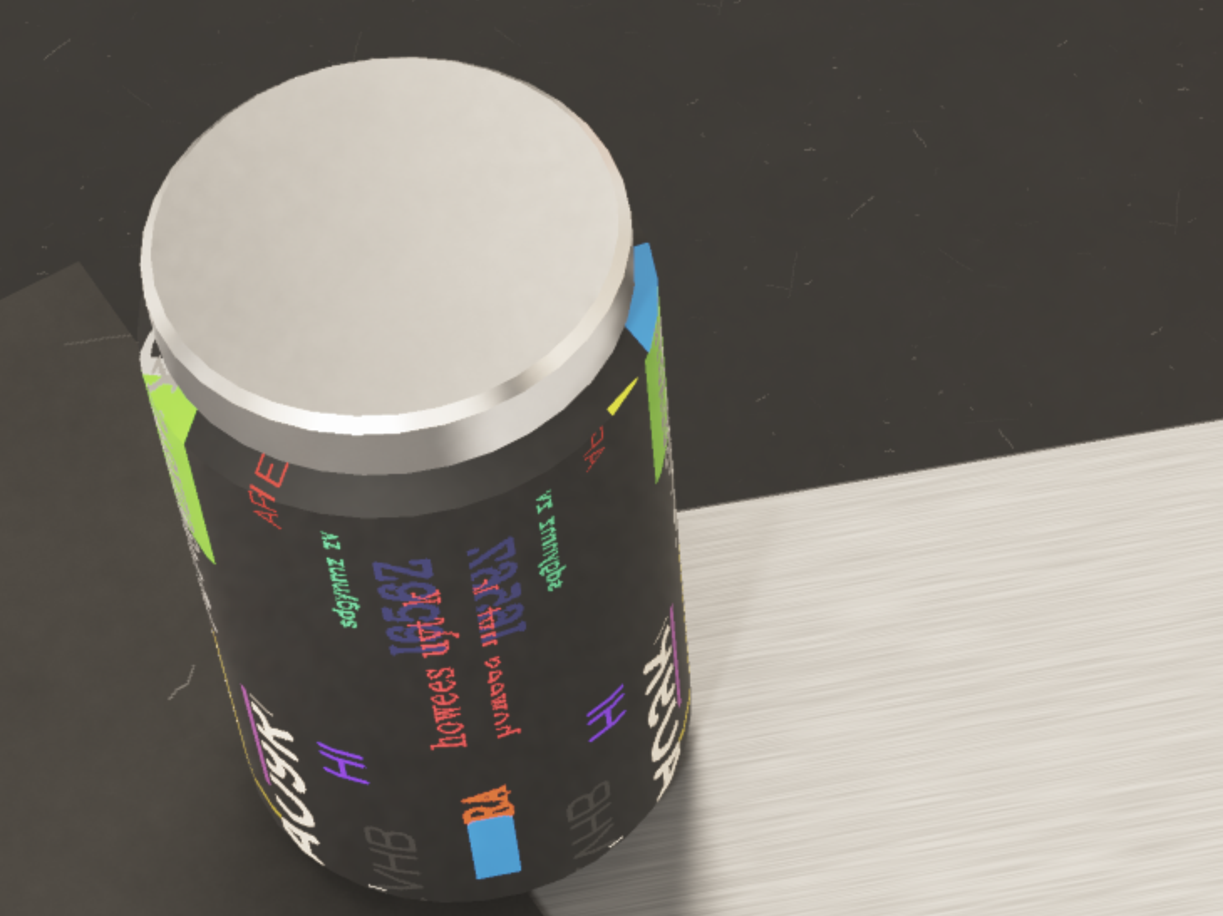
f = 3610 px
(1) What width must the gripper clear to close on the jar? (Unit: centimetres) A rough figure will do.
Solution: 9cm
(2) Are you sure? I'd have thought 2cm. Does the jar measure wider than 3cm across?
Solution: Yes
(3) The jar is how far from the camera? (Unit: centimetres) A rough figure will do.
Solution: 58cm
